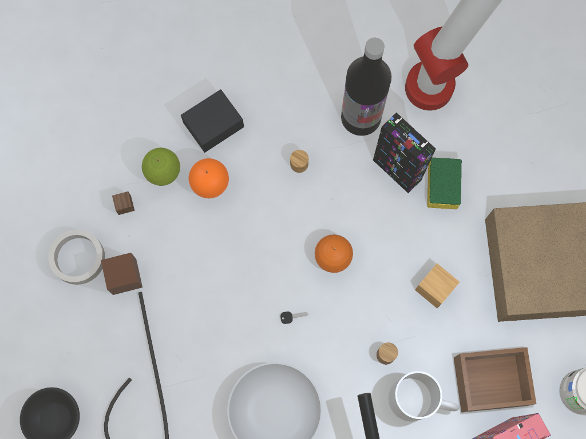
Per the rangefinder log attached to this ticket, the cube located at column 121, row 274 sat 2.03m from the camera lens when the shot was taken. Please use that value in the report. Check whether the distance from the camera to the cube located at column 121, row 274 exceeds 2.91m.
no

